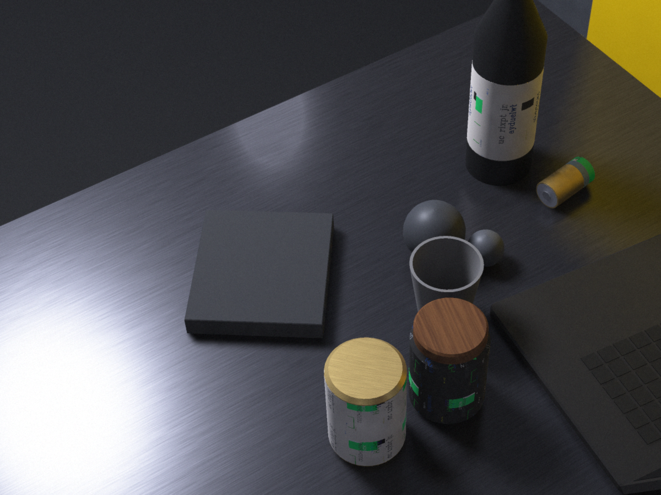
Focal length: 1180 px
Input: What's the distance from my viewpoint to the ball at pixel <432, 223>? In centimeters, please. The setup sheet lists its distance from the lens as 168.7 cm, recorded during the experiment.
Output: 168.7 cm.
